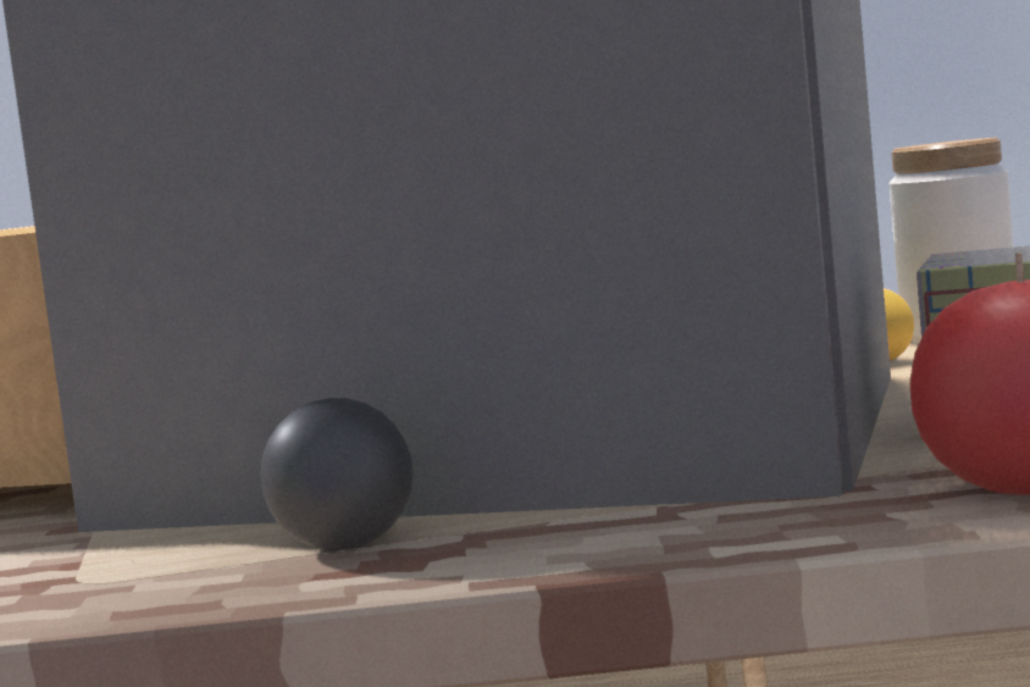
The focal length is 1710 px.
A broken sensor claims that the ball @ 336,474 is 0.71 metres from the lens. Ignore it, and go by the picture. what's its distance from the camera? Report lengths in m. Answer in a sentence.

Relative to the camera, the ball @ 336,474 sits at a depth of 0.61 metres.

